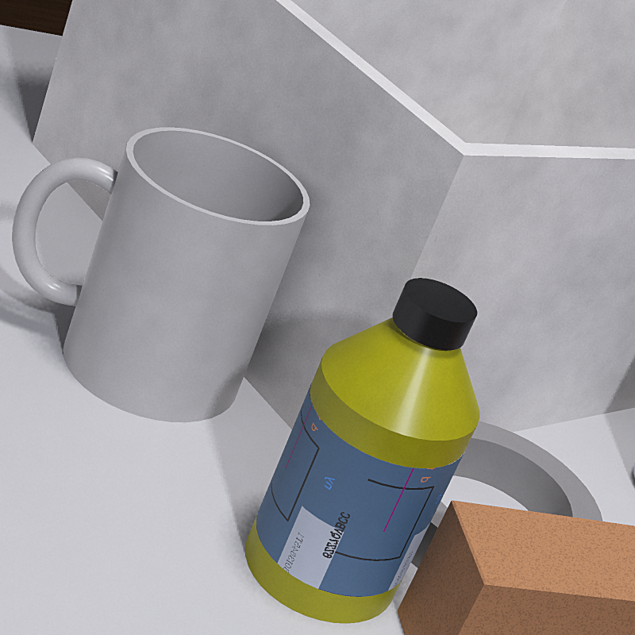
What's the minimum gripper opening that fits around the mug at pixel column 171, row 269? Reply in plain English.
Just about 11.9 cm.
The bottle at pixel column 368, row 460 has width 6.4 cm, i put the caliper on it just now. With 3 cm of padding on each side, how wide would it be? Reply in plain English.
It works out to 12.4 cm.
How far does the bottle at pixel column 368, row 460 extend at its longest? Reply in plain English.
14.5 cm end to end.
